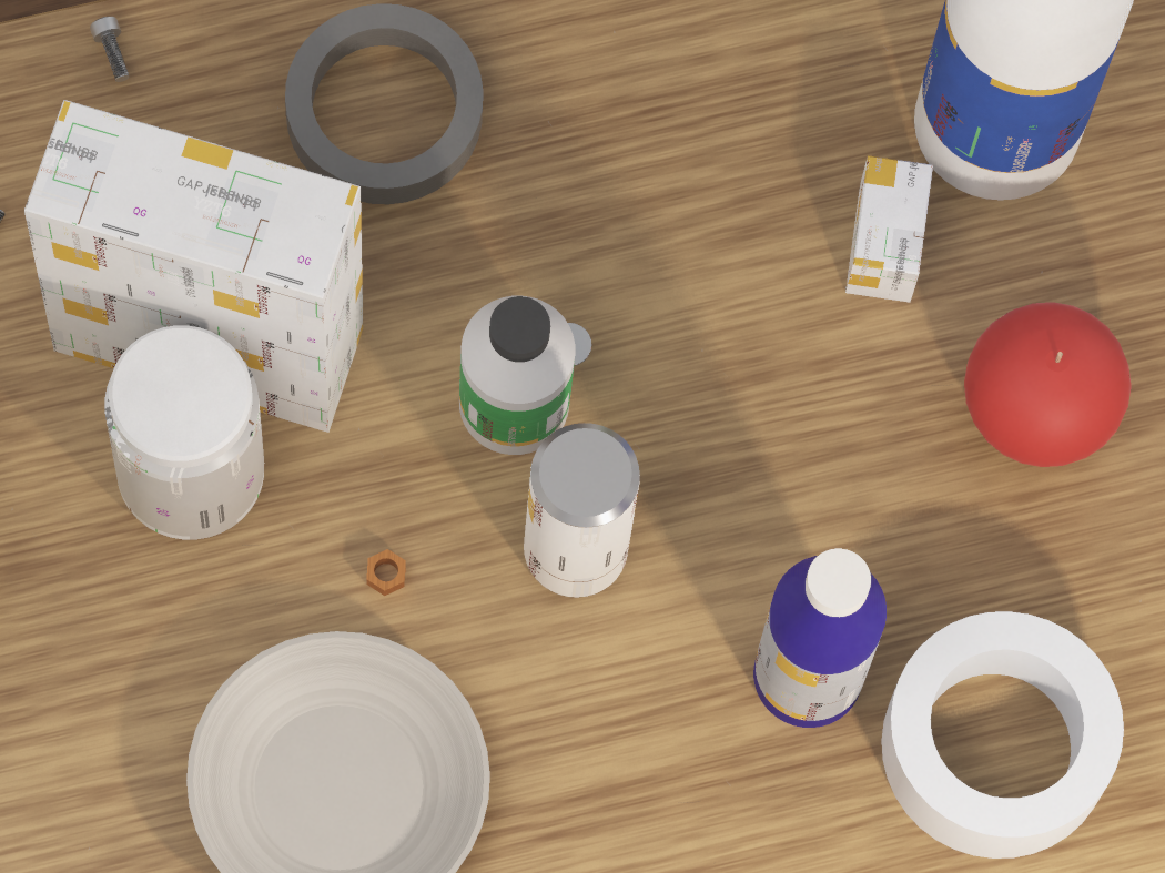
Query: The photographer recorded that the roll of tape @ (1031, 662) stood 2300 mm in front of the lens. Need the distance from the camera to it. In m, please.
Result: 2.3 m
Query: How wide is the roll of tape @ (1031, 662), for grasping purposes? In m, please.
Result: 0.11 m
